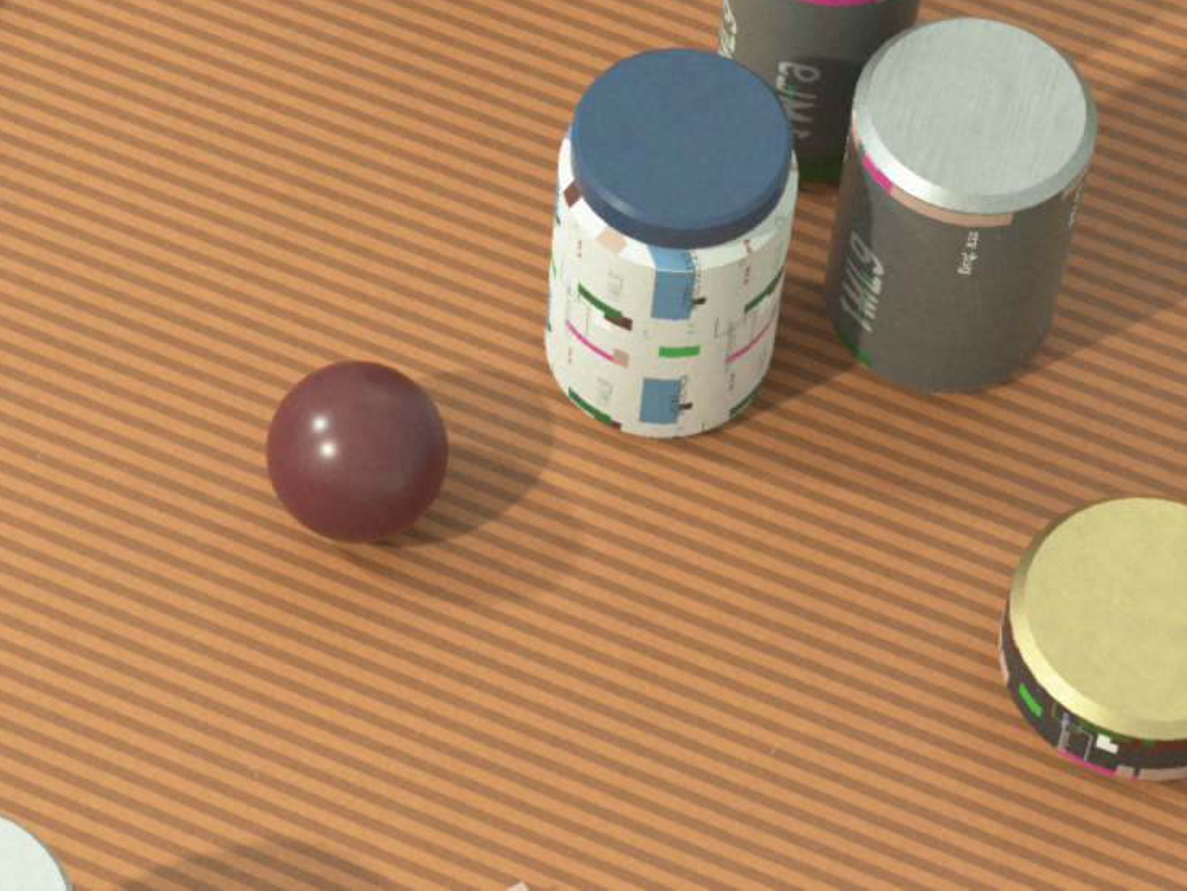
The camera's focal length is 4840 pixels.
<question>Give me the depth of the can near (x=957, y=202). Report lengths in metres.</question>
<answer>~1.46 m</answer>
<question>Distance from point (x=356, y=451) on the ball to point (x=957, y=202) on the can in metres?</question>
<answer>~0.2 m</answer>
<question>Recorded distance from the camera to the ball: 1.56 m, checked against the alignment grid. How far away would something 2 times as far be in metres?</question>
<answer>3.12 m</answer>
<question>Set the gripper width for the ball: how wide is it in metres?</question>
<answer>~0.06 m</answer>
